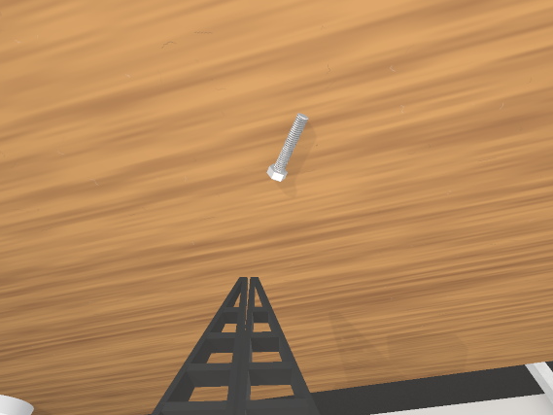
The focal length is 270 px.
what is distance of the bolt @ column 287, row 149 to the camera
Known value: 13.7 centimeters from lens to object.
13.7 centimeters
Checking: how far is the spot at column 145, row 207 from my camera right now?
16.6 centimeters
